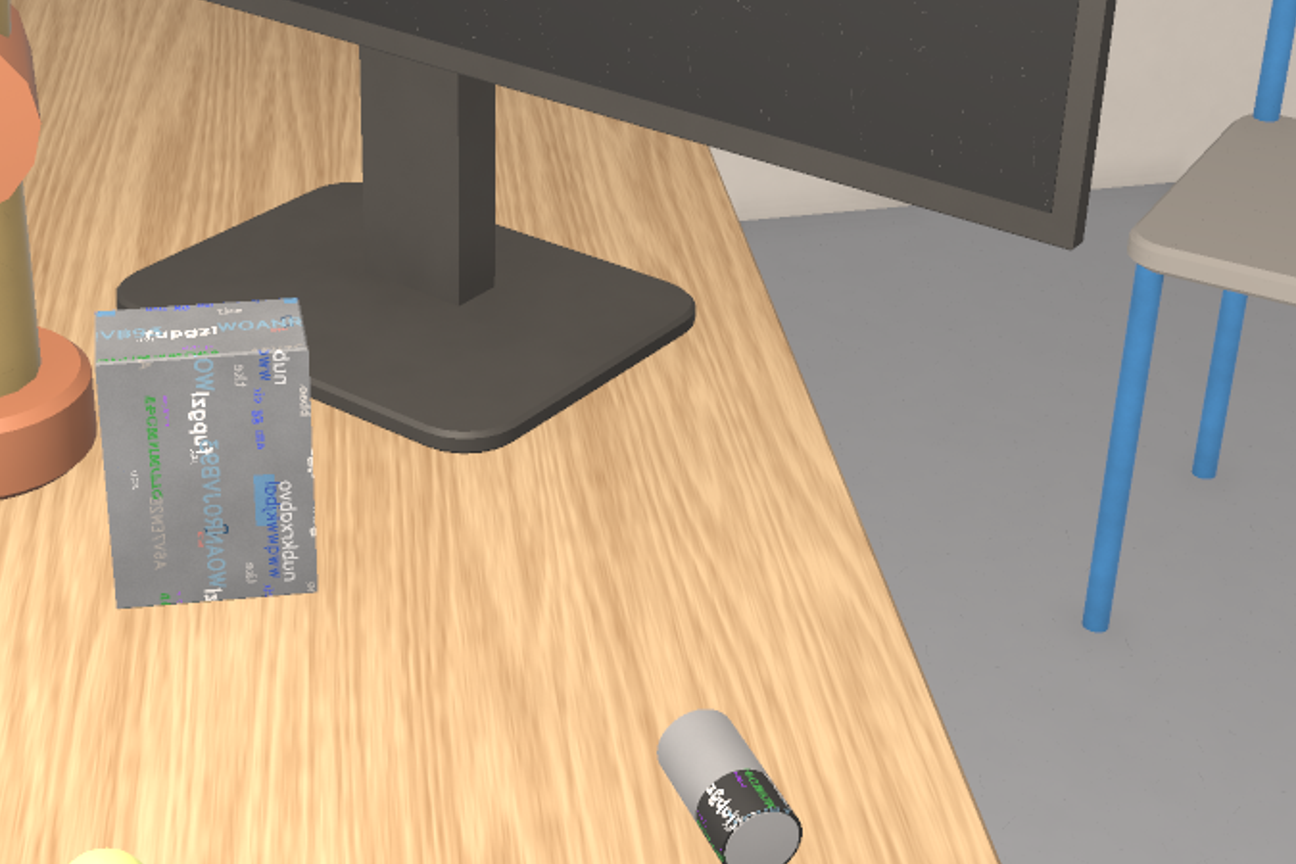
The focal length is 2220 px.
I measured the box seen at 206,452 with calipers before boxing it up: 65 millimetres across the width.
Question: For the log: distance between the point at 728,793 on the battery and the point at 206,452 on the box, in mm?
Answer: 200 millimetres.

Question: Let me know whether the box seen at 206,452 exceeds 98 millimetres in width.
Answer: No.

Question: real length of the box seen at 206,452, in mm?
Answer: 97 millimetres.

